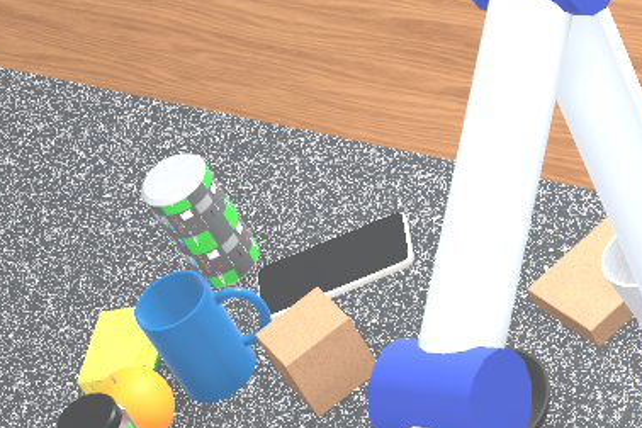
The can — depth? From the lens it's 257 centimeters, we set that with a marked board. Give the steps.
Distance ≈ 257.0 cm (from the question)
No estimate is needed, so the answer is 257.0 cm.
